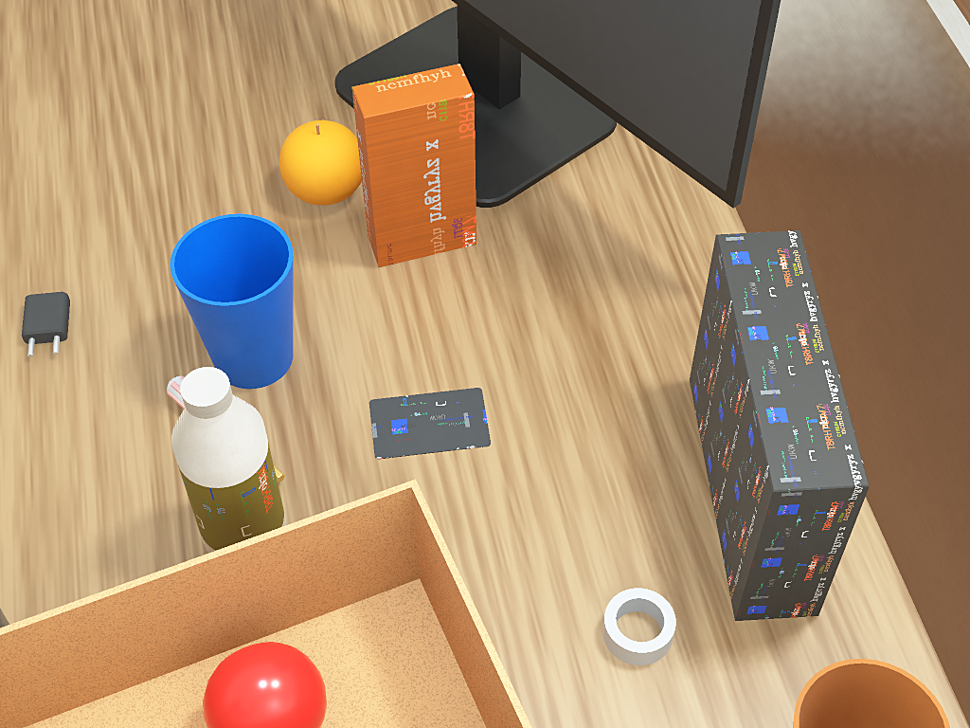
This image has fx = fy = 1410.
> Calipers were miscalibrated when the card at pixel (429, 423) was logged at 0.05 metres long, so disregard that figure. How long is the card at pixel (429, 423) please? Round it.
0.09 metres
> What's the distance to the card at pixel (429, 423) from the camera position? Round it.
1.05 metres
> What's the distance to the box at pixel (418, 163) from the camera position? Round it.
1.06 metres
